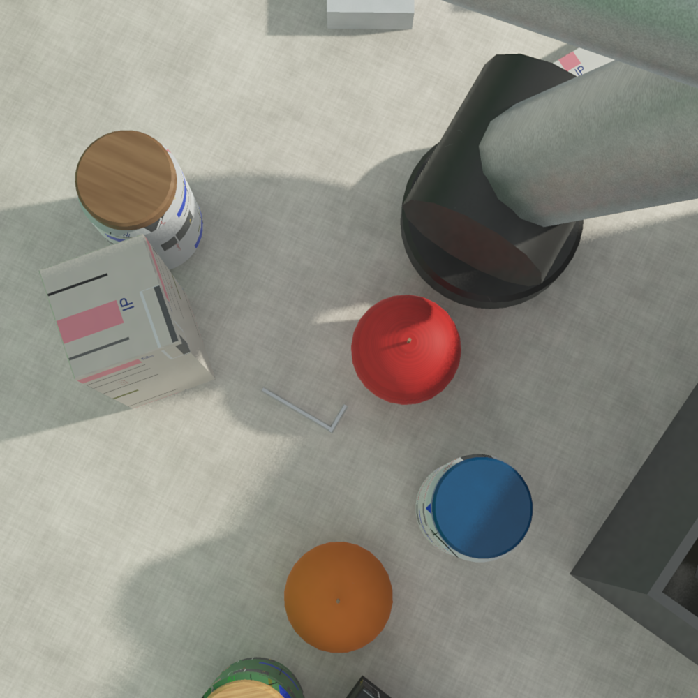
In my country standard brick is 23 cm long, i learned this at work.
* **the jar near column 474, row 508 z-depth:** 72 cm
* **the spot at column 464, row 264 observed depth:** 84 cm
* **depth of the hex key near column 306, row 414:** 86 cm
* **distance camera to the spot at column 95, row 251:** 68 cm
